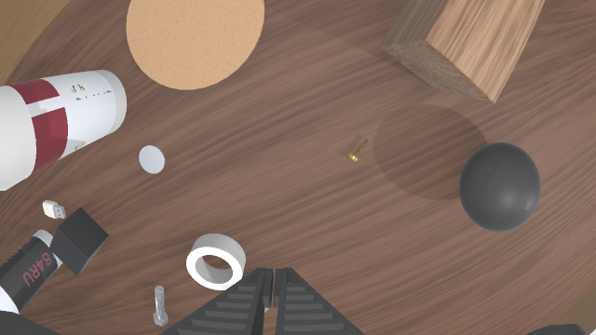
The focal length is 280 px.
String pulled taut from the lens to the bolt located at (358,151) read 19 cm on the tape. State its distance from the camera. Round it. 19 cm
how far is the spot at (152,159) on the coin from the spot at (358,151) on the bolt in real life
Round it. 15 cm
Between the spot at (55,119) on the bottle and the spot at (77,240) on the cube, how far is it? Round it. 14 cm
